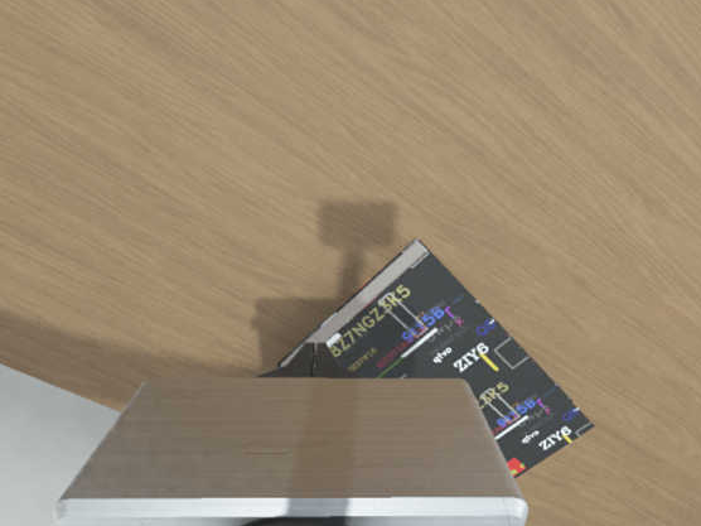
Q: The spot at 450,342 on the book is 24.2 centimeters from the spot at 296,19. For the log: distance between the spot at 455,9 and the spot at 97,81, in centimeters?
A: It comes to 22.7 centimeters.
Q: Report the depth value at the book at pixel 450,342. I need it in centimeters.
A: The camera is 29.4 centimeters from the book at pixel 450,342.
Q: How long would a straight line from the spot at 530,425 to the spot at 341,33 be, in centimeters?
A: 33.7 centimeters
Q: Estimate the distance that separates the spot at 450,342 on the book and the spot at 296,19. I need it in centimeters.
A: The stated value is 24.2 centimeters.
